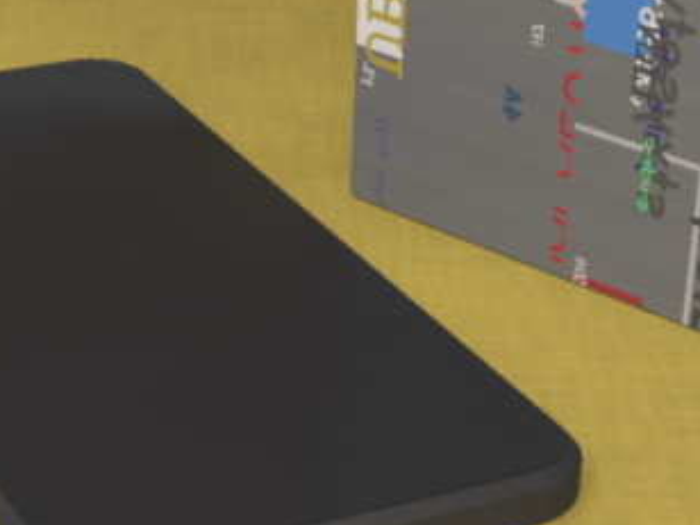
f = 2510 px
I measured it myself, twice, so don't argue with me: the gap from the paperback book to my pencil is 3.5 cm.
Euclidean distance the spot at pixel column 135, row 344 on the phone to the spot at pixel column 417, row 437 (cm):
4.3
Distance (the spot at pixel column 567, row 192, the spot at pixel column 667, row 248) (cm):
1.8
